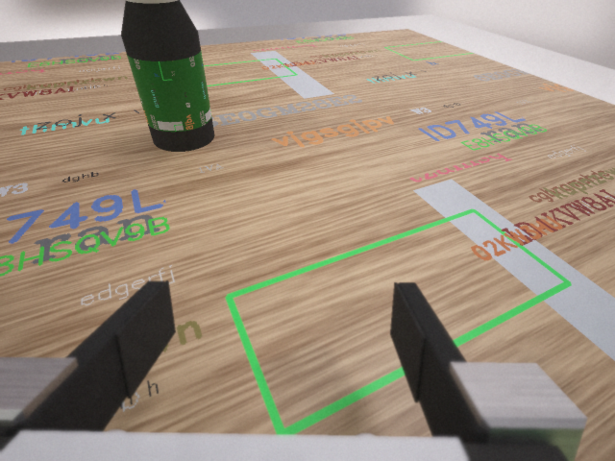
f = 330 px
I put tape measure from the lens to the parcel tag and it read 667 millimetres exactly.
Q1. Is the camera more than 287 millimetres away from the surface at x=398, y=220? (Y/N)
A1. N

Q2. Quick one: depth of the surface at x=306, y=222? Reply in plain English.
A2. Somewhere near 183 millimetres.

